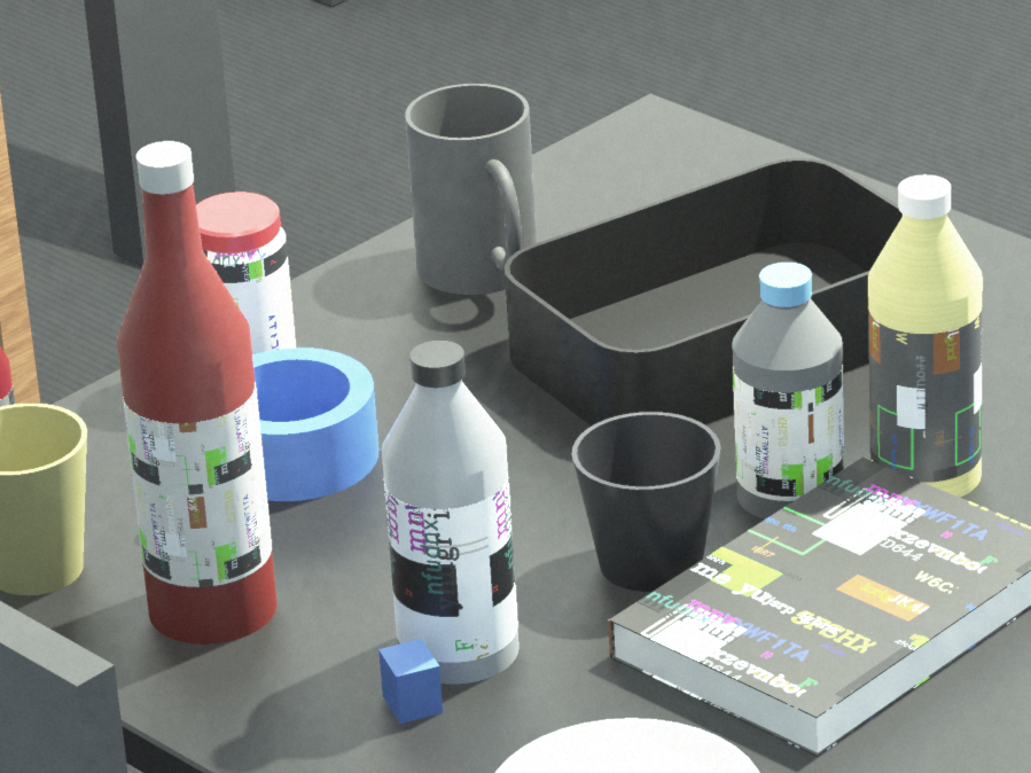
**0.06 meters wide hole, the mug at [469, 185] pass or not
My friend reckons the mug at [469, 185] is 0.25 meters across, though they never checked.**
nope

